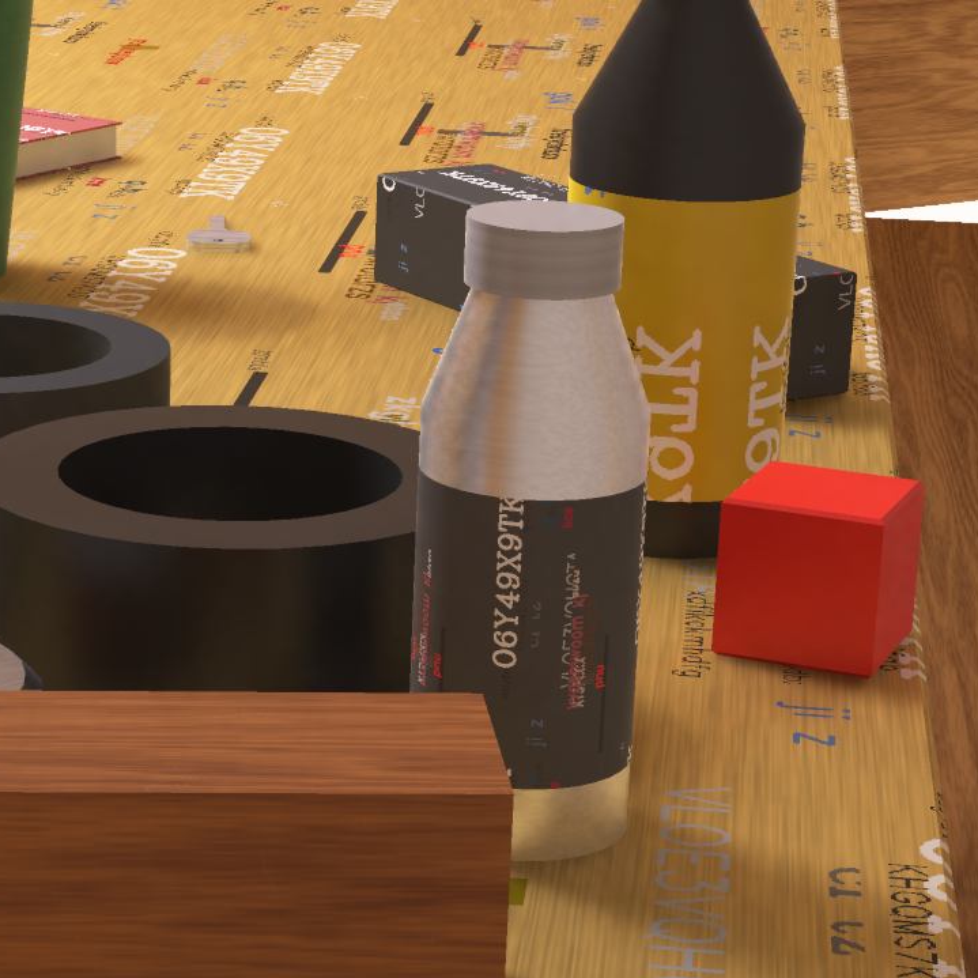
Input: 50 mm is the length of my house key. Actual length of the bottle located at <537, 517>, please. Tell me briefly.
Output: Around 128 mm, longest side.
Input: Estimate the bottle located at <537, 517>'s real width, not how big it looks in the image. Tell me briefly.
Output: I'd estimate 44 mm.
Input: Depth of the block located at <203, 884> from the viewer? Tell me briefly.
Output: About 534 mm.
